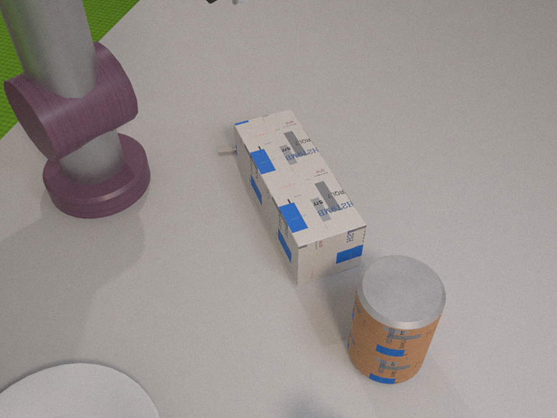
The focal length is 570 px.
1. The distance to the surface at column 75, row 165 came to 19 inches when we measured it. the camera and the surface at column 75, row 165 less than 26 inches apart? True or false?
true
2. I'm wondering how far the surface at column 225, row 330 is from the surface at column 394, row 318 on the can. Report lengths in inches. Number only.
6
